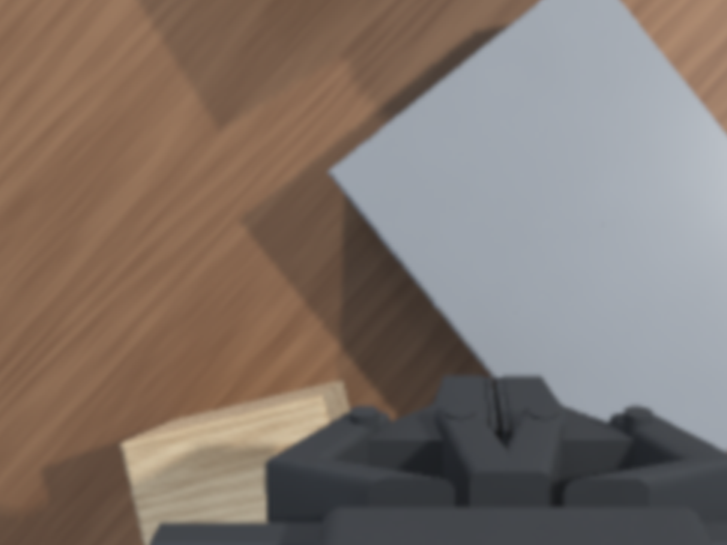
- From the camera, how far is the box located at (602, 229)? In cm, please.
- ~25.9 cm
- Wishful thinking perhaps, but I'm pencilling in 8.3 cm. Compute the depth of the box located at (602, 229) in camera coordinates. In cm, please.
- ~25.9 cm
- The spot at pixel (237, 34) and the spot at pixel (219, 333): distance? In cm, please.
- ~9.8 cm
